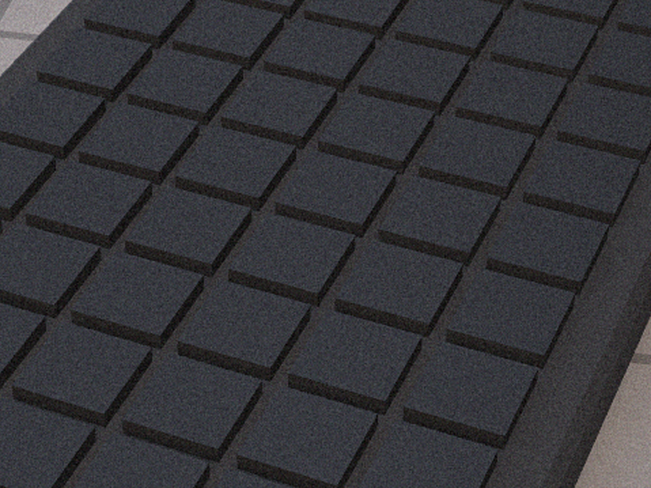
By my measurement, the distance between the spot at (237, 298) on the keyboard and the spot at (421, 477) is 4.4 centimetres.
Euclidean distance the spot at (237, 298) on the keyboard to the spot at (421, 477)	4.4 centimetres
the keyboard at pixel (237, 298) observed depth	28.7 centimetres
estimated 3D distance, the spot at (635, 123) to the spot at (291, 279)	6.7 centimetres
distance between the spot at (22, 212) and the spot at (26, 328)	3 centimetres
